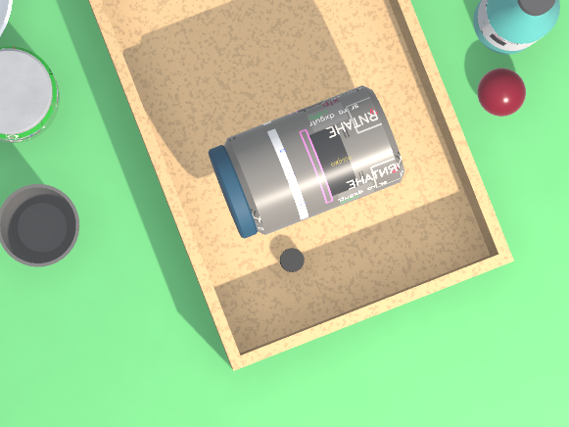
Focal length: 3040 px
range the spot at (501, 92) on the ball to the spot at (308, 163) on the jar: 0.21 metres.
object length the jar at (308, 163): 0.15 metres.
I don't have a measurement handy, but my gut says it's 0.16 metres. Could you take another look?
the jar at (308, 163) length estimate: 0.15 metres.
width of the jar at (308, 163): 0.09 metres.
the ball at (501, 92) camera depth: 2.67 metres.
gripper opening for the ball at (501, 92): 0.04 metres.
